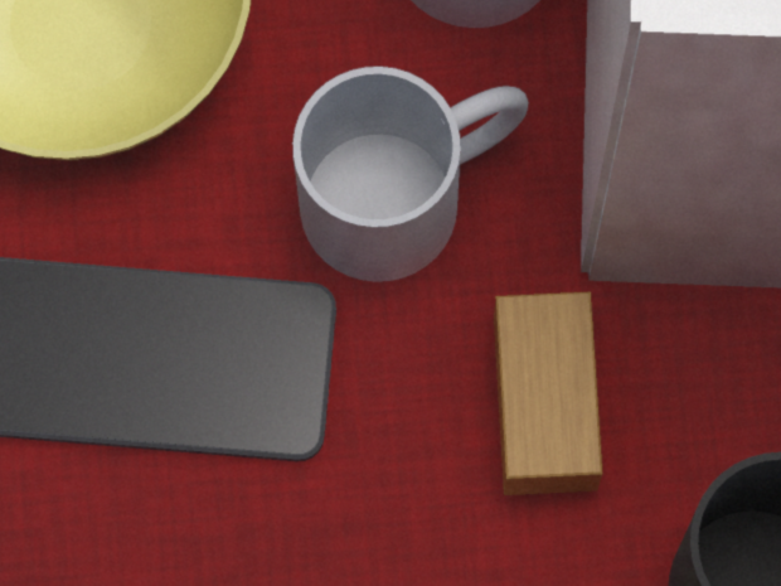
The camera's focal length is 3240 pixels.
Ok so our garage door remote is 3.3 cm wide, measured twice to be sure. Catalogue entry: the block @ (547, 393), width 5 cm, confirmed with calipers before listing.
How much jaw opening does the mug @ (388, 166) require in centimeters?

9

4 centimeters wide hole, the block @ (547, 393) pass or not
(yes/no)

No

